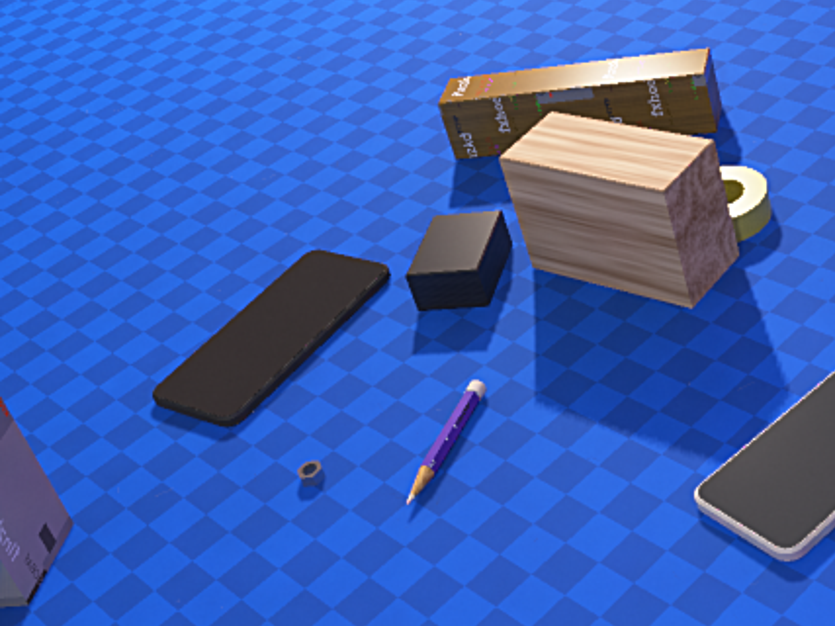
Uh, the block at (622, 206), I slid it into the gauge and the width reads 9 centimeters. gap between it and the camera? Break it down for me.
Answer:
True size = 9.0 cm (from the question)
Edge pixels: (605, 284), (632, 126)
Apparent size = sqrt((632 - 605)**2 + (284 - 126)**2) = 160 px
Focal length ~ 1520 px
Depth = focal length * true size / apparent size = 1520 * 9.0 / 160 = 85.5 cm
